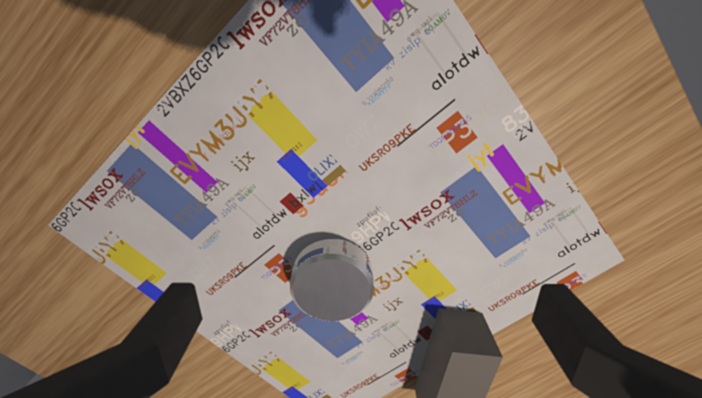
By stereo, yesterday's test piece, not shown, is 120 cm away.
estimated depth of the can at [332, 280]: 35 cm
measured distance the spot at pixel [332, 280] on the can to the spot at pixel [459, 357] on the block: 15 cm
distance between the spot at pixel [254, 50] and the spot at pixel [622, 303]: 47 cm
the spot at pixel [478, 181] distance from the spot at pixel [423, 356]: 23 cm
